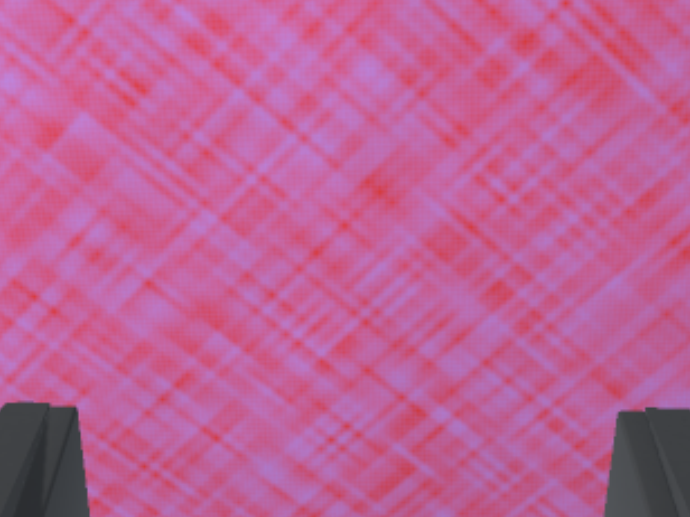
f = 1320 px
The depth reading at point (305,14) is 0.38 m.
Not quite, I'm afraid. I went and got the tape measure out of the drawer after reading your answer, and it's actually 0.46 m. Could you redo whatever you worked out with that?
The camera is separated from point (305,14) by 0.46 m.
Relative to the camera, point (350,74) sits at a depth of 0.47 m.
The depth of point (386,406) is 0.54 m.
